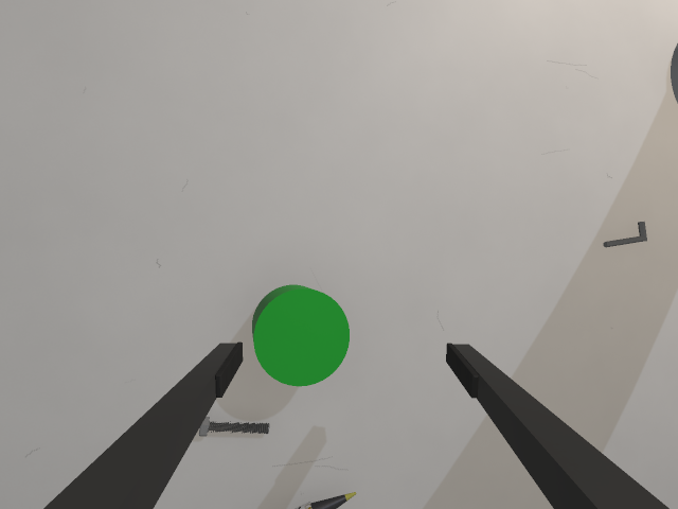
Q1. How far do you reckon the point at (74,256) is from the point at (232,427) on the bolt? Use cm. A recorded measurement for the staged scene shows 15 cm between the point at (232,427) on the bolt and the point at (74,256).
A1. The 3D distance between the point at (232,427) on the bolt and the point at (74,256) comes to 15 centimetres.

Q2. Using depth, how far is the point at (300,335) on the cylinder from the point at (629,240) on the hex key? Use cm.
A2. A straight line from the point at (300,335) on the cylinder to the point at (629,240) on the hex key would be 31.5 centimetres long.

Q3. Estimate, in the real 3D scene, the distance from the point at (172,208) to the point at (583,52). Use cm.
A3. Between the point at (172,208) and the point at (583,52), the distance is 37.5 centimetres.

